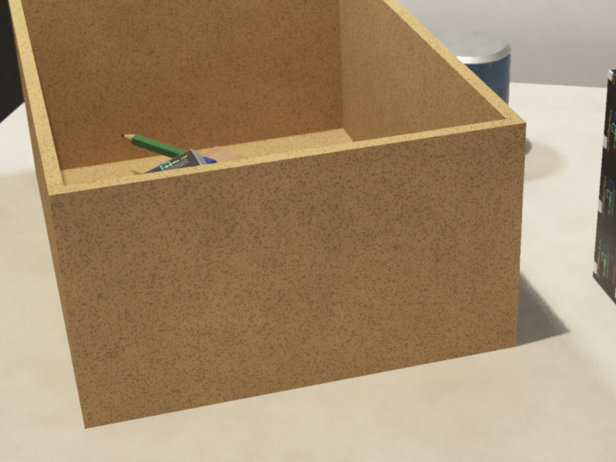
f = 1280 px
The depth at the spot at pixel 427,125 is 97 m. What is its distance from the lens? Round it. 97 m can't be right. It looks like about 97 centimeters.
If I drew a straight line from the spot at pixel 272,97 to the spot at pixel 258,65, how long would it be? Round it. 4 centimeters
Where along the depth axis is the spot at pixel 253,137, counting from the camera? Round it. 120 centimeters
